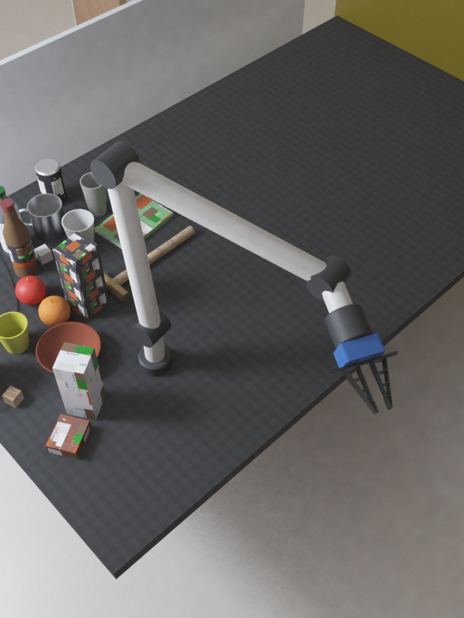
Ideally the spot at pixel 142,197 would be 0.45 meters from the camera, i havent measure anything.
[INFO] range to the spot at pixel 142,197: 2.07 meters
